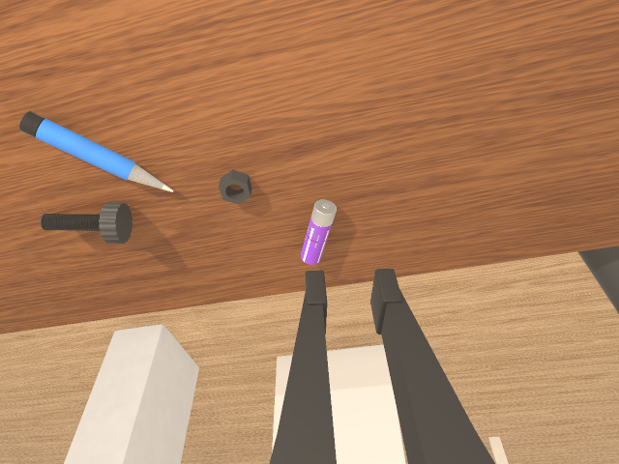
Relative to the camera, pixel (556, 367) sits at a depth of 2341 millimetres.
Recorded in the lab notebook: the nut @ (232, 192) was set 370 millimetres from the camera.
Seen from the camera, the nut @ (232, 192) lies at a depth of 370 millimetres.
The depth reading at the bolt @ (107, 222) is 357 millimetres.
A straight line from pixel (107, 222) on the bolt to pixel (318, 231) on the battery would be 189 millimetres long.
